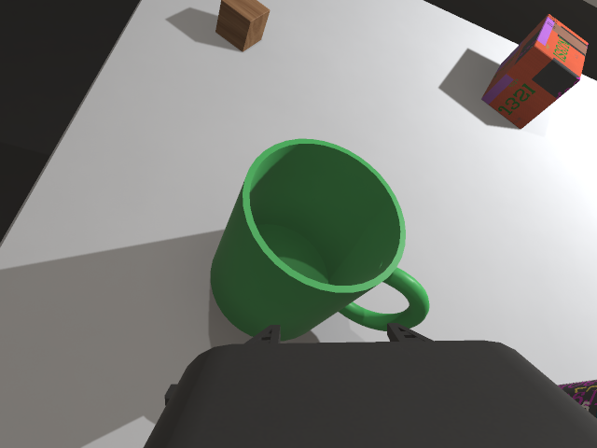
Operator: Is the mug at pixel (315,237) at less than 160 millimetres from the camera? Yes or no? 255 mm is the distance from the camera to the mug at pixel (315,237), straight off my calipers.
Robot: no
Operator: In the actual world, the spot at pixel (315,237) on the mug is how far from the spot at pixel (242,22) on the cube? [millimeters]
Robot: about 199 millimetres
